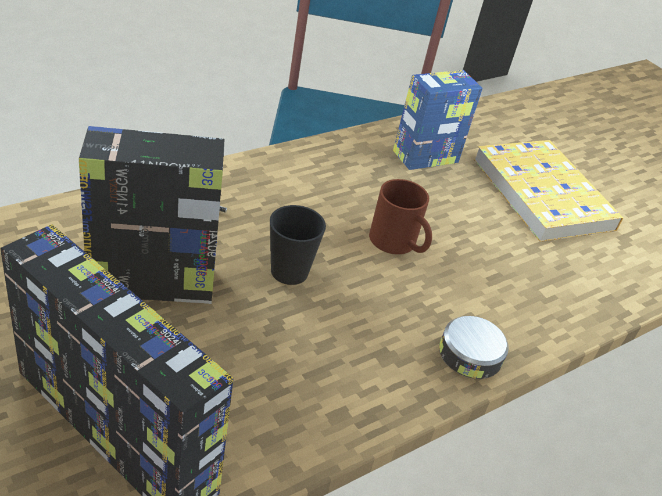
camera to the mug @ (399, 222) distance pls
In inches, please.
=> 44.4 inches.
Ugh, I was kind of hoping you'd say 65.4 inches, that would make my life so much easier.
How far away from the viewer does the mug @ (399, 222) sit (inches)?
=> 44.4 inches.
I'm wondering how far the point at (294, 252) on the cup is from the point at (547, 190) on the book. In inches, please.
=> 19.7 inches.
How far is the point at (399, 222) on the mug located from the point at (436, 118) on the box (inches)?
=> 9.7 inches.
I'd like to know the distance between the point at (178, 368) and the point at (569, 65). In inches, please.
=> 139.9 inches.
